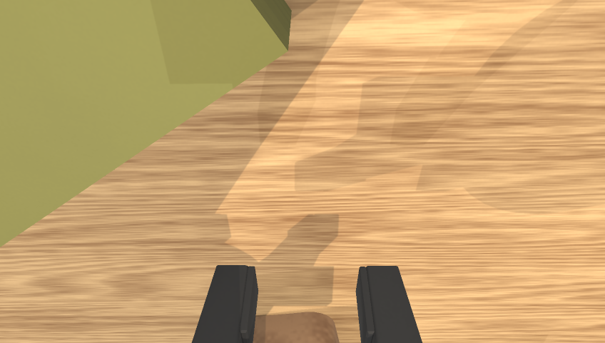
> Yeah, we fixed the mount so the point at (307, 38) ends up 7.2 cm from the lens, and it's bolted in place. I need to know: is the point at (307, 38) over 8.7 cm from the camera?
no
